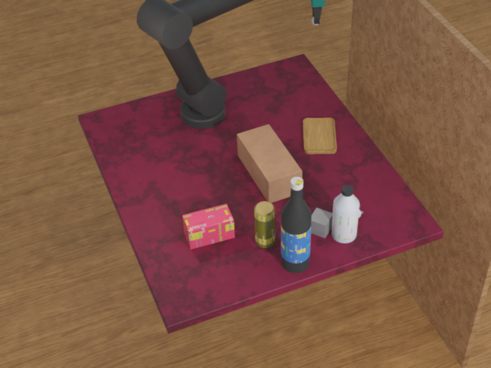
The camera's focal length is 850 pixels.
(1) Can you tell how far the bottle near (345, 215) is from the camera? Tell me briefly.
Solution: Roughly 2.22 m from the viewpoint.
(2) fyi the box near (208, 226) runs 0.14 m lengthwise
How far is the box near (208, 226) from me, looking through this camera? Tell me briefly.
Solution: 2.33 m.
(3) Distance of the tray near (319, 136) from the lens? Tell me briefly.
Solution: 2.69 m from the camera.
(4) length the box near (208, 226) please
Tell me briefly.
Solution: 0.14 m.
